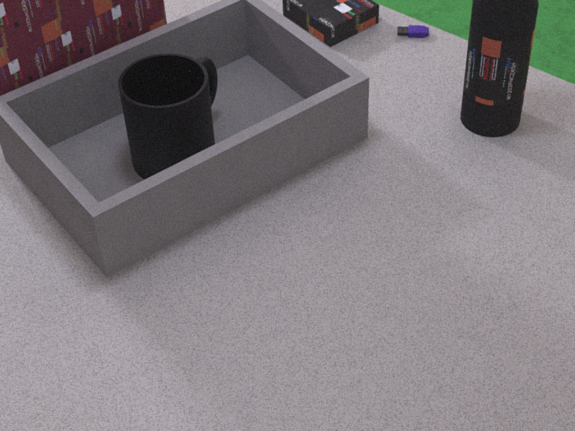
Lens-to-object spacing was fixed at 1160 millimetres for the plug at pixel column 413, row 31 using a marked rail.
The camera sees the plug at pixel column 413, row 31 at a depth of 1160 millimetres.
